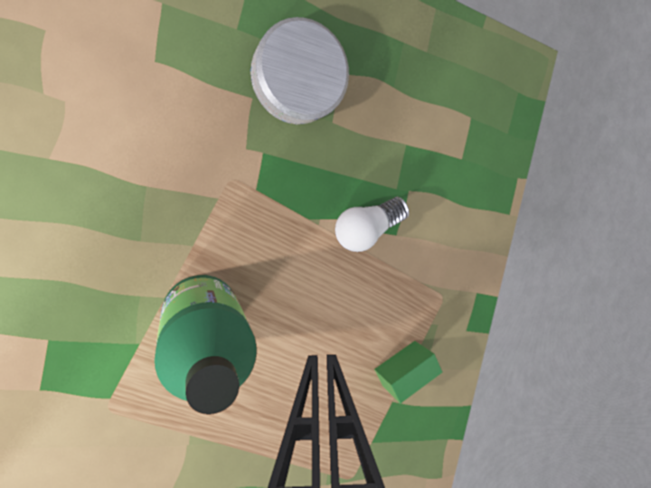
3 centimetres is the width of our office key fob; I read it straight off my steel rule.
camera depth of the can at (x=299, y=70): 33.8 centimetres.
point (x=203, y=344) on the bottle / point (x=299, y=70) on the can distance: 23.9 centimetres.
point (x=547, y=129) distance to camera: 161.9 centimetres.
